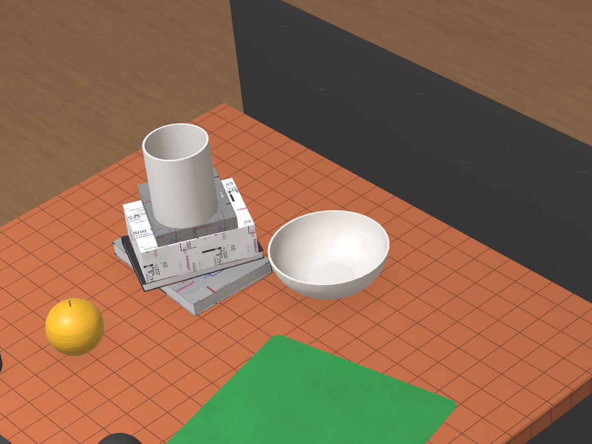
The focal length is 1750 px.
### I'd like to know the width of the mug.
0.09 m

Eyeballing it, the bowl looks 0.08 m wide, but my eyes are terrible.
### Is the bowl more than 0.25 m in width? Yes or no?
No

